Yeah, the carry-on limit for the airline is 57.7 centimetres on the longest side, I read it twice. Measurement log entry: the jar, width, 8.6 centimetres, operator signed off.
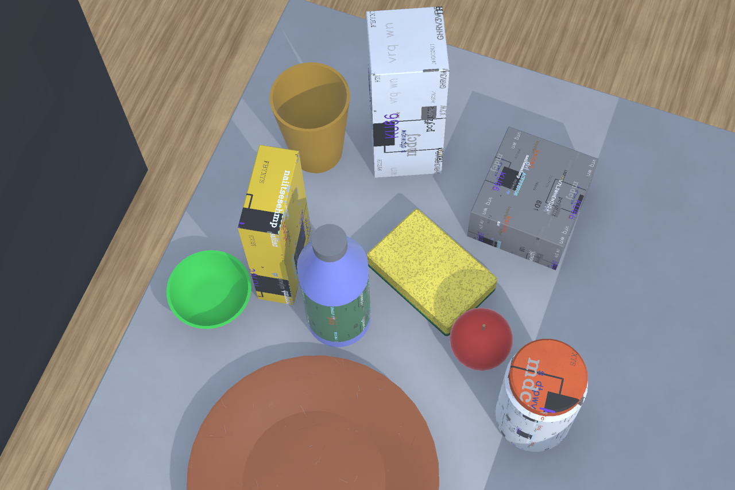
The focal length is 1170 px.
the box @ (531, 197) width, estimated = 12 centimetres
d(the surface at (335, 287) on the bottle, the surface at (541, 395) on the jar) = 24.8 centimetres
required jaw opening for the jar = 8.6 centimetres
